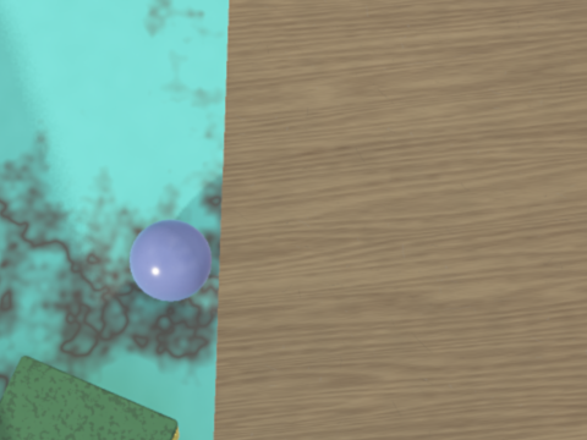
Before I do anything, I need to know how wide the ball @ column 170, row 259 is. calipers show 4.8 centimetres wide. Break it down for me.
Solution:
Actual size = 4.8 cm (from the question)
Answer: 4.8 cm
